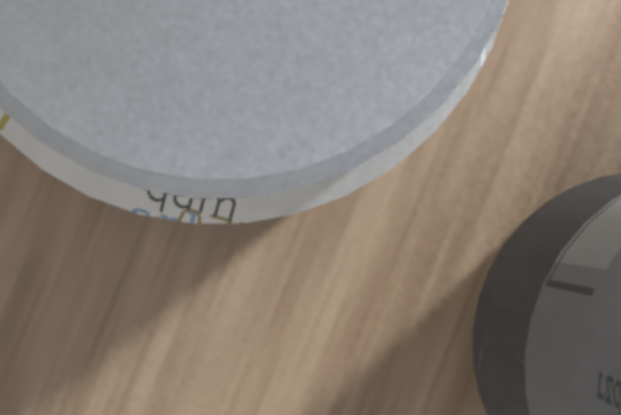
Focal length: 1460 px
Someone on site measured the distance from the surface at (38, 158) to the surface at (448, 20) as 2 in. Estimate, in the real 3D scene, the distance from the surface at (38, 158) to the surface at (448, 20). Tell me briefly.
According to the information above, 2 in.
